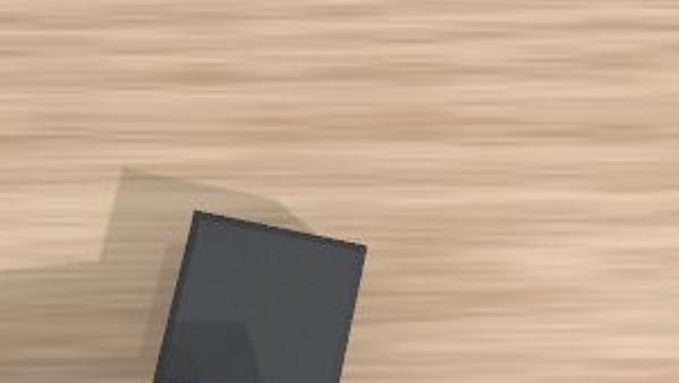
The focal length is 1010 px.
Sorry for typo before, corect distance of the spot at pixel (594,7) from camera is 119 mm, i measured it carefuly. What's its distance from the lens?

119 mm

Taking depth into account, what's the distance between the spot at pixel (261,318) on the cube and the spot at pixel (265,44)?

about 38 mm

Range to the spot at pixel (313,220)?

about 112 mm

